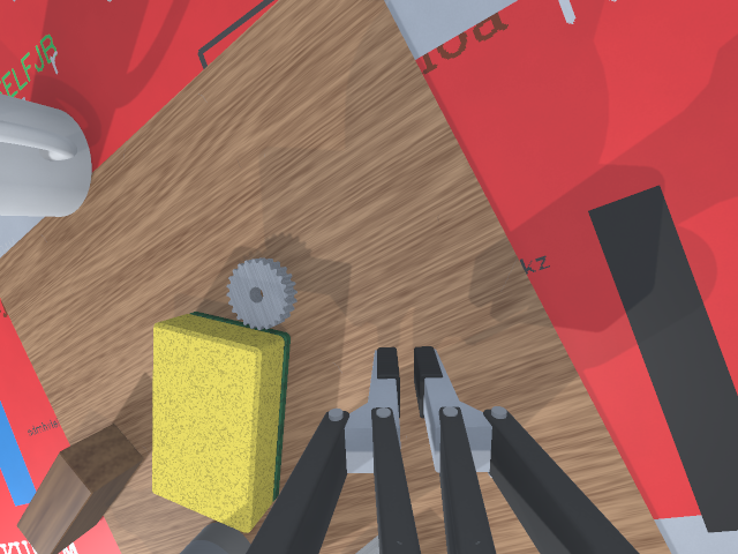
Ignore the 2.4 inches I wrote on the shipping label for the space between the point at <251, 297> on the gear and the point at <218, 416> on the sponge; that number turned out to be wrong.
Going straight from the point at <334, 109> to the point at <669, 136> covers 5.8 inches.
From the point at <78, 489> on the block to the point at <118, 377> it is 2.8 inches.
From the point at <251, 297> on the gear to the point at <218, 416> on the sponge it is 2.6 inches.
